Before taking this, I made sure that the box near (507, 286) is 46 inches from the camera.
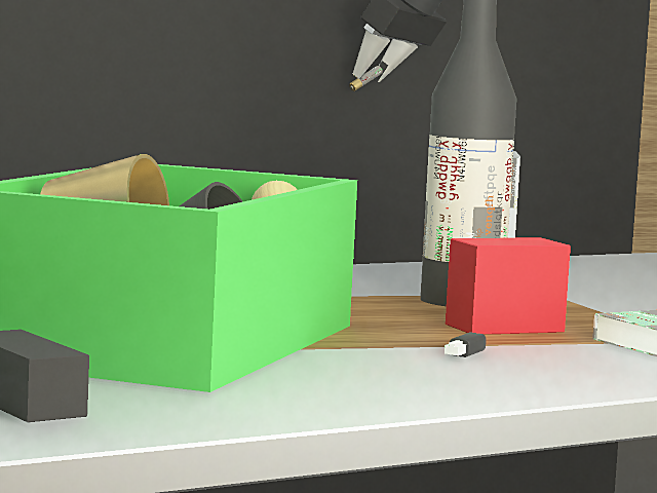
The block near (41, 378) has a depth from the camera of 33.9 inches.
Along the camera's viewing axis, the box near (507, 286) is 46 inches out.
